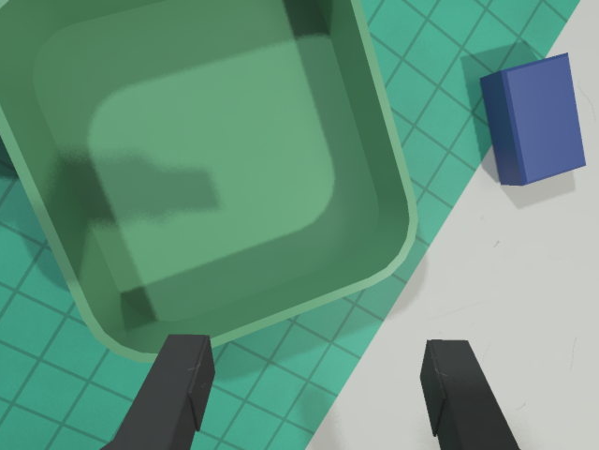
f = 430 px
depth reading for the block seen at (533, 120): 17.9 cm.
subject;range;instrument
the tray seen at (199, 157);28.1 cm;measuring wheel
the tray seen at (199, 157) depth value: 28.1 cm.
